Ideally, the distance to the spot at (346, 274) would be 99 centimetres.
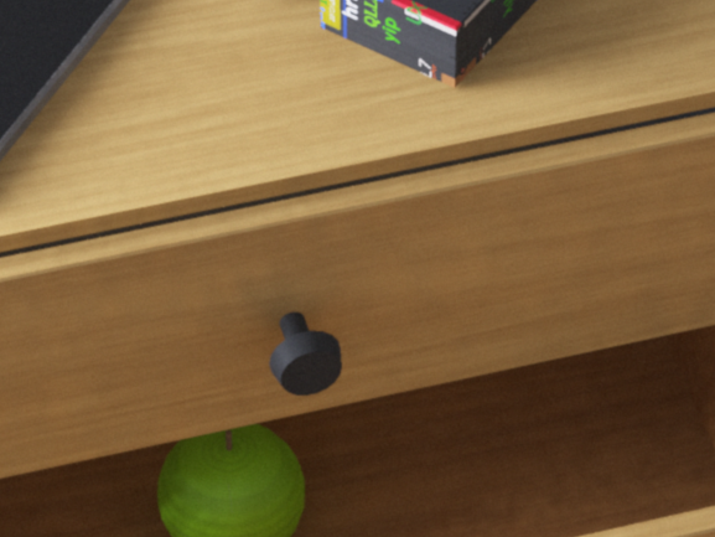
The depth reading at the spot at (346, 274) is 135 centimetres.
